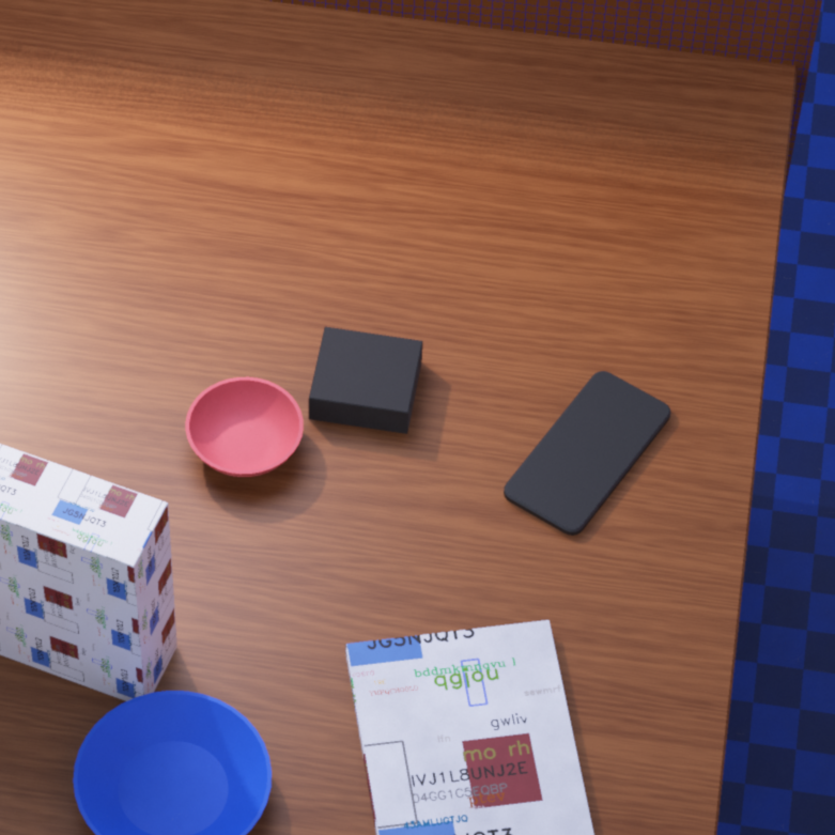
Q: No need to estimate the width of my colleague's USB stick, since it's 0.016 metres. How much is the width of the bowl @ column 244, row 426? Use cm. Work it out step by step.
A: Depth ~ 256.7 cm
Edges: (186, 427), (303, 427)
Apparent span = 303 - 186 = 117 px
Focal length ~ 3240 px
True span = depth * apparent span / focal length = 256.7 * 117 / 3240 = 9.3 cm
